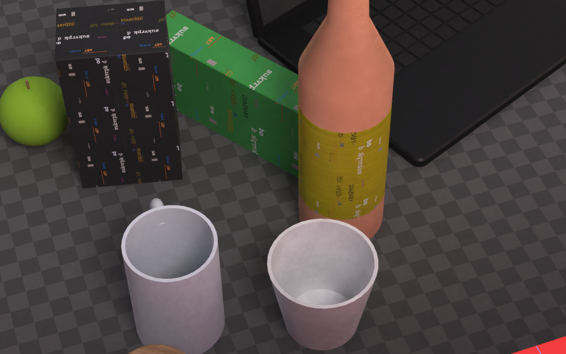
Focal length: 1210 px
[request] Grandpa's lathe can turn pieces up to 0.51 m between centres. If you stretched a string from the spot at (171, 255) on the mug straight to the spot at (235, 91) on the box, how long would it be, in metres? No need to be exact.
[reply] 0.17 m
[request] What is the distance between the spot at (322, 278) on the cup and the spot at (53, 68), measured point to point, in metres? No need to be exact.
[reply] 0.38 m
